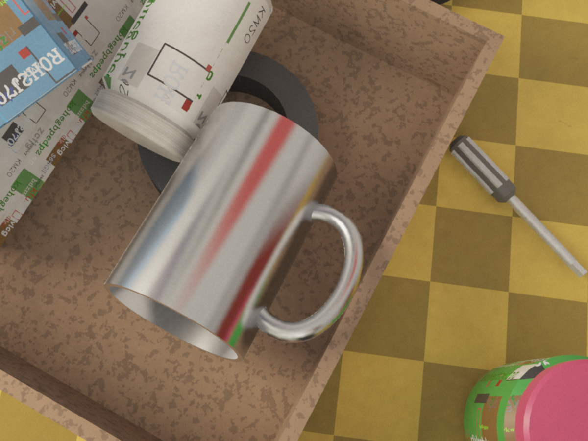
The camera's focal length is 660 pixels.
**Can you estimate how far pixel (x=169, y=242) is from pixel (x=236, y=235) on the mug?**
3.1 cm

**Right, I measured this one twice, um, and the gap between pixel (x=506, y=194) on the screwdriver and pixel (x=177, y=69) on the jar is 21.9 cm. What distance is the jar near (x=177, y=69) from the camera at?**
35.2 cm

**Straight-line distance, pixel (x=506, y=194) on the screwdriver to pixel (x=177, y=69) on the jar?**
21.9 cm

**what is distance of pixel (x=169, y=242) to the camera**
30.6 cm

